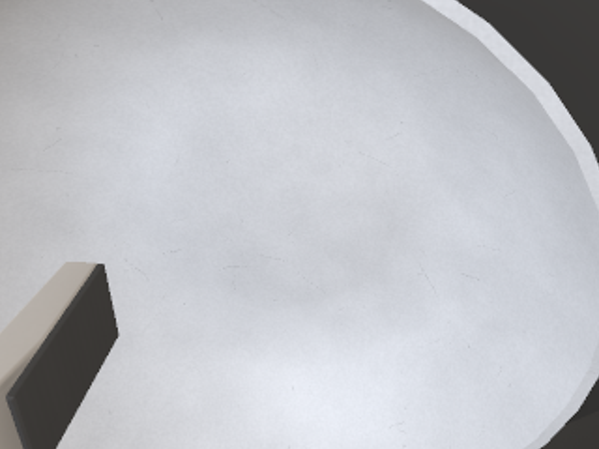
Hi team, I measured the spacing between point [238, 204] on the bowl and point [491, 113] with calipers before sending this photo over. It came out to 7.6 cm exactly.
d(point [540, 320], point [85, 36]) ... 12.2 cm
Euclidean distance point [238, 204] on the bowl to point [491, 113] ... 7.6 cm
